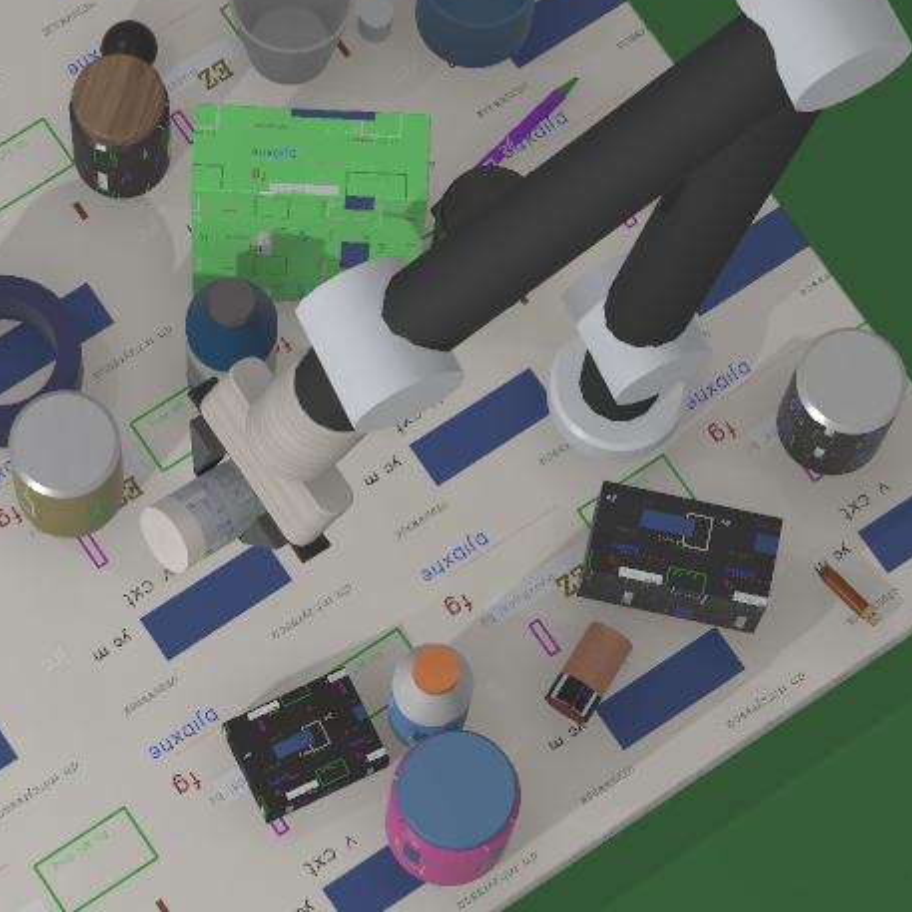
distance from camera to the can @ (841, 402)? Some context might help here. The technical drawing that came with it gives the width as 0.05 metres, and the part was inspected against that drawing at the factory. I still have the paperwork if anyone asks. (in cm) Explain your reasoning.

Real size = 5.0 cm (given)
Edge pixels: (792, 377), (889, 425)
Size in the image = √((889 − 792)² + (425 − 377)²) = 108 px
Focal length ≈ 4220 px
Distance = focal length × real size / size in the image = 4220 × 5.0 / 108 = 195.4 cm
